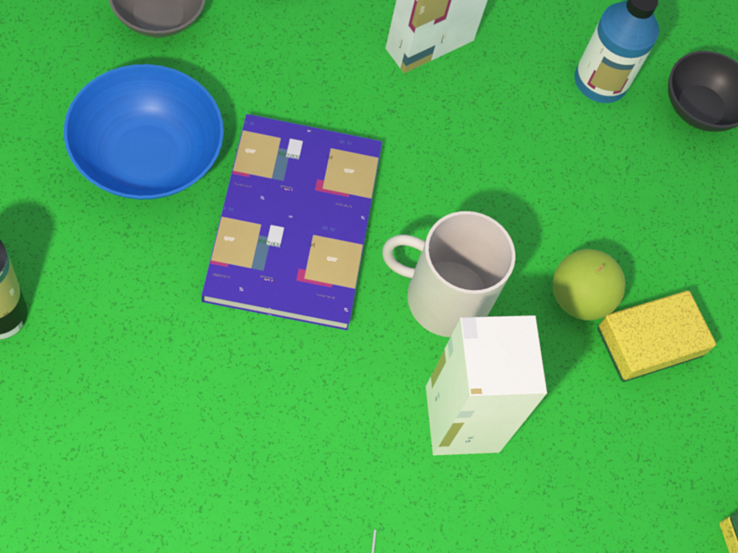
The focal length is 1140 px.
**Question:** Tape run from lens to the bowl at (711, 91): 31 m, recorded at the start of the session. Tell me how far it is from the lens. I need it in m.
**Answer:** About 1.32 m, going by the photo. Is 31 m a typo?

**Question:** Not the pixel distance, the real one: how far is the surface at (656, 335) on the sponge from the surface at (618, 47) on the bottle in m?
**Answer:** 0.31 m.

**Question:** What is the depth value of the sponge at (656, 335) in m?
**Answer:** 1.145 m.

